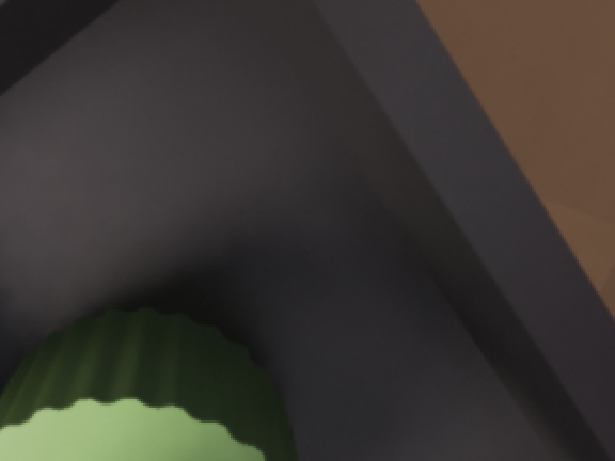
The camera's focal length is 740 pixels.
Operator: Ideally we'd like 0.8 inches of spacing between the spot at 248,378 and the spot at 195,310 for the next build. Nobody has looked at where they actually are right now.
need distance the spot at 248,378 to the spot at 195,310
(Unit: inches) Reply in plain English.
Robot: Roughly 0.6 inches.
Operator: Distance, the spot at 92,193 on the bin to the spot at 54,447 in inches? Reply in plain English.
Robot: Estimated: 1.6 inches.
